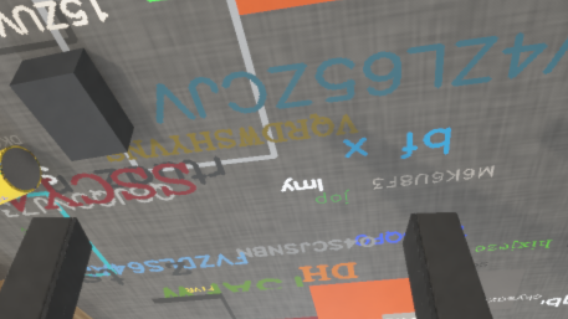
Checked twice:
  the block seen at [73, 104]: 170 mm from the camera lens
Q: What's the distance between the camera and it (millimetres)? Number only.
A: 170
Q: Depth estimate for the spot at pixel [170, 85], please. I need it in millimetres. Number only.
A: 180
